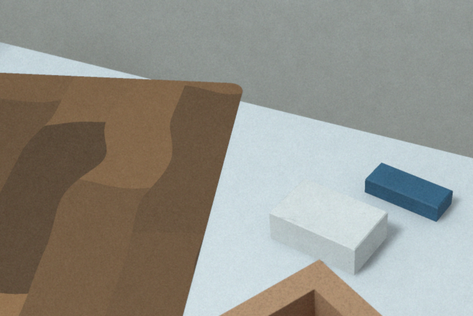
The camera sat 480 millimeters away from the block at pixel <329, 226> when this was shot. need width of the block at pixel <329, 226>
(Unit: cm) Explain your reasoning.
Distance = 48.0 cm (as stated)
Edge pixels: (313, 256), (341, 194)
Size in pixels = sqrt((341 - 313)**2 + (256 - 194)**2) = 68 px
Focal length ~ 880 px
True size = distance * size in pixels / focal length = 48.0 * 68 / 880 = 3.7 cm
